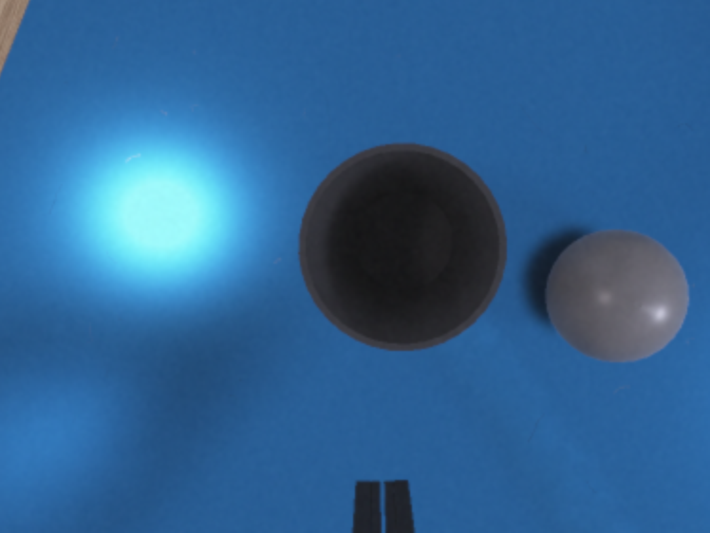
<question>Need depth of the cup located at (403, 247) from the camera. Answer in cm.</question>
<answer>Approximately 35.1 centimetres.</answer>
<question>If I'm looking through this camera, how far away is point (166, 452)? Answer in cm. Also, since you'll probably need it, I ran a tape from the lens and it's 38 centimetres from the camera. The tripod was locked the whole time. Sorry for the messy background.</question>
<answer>38 centimetres.</answer>
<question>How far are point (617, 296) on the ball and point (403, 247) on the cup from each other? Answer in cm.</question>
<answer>Approximately 11.8 centimetres.</answer>
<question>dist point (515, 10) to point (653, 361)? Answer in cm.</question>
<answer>Approximately 21 centimetres.</answer>
